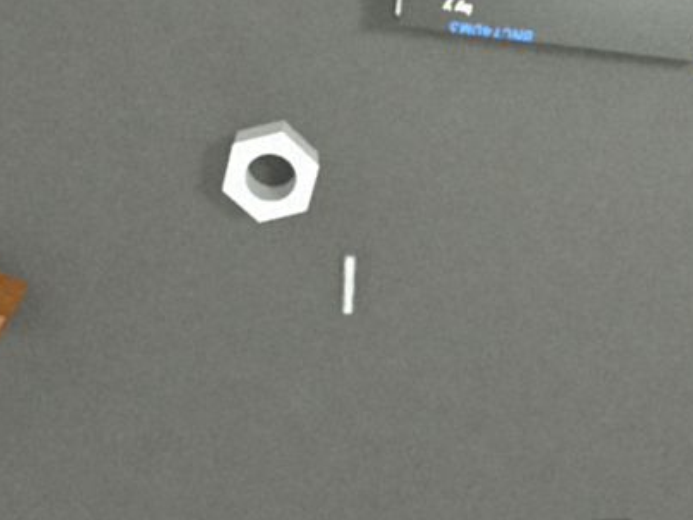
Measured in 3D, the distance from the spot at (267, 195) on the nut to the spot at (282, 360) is 4 inches.
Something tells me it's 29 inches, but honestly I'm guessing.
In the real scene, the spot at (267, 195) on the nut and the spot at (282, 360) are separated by 4 inches, point to point.
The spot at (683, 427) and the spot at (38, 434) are 14.8 inches apart.
